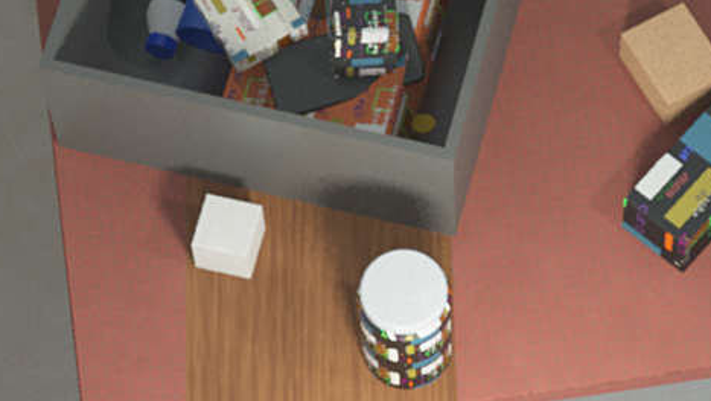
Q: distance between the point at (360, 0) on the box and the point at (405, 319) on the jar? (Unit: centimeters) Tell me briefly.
Around 31 centimetres.
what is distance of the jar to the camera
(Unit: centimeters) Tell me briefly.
The depth is 303 centimetres.
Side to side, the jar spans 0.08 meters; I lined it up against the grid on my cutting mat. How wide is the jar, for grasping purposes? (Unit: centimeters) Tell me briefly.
8 centimetres wide.
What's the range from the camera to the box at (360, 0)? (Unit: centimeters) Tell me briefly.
It's 301 centimetres away.
